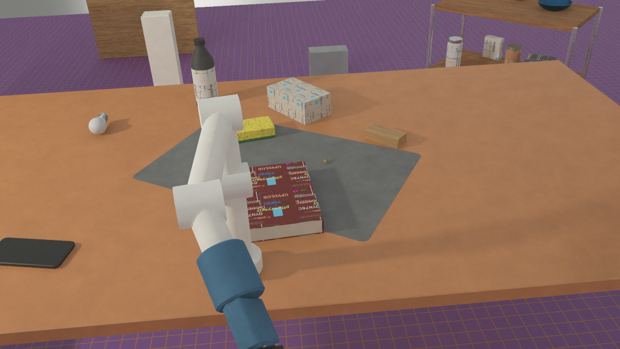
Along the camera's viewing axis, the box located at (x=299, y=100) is 141.4cm out.
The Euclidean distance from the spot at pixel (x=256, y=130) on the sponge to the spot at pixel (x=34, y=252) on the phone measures 56.6cm.
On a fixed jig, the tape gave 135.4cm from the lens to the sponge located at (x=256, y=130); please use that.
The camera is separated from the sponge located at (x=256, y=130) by 135.4cm.
